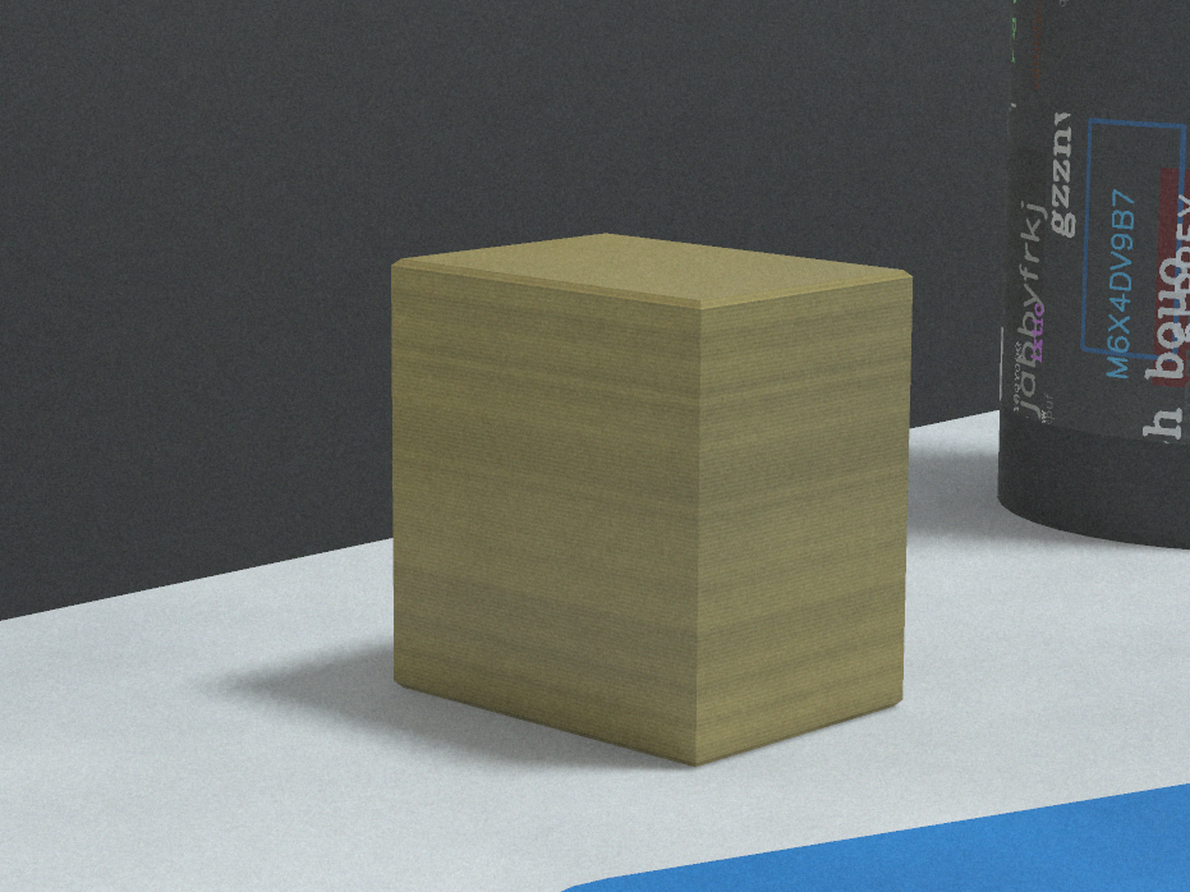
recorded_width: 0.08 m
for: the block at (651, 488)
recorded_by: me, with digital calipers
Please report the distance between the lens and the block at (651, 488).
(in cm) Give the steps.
True span = 8.0 cm (your figure)
Endpoints: (392, 494), (906, 506)
Span in pixels = sqrt((906 - 392)^2 + (506 - 494)^2) = 514 px
Focal length: about 3180 px
Distance = focal length * true span / span in pixels = 3180 * 8.0 / 514 = 49.5 cm
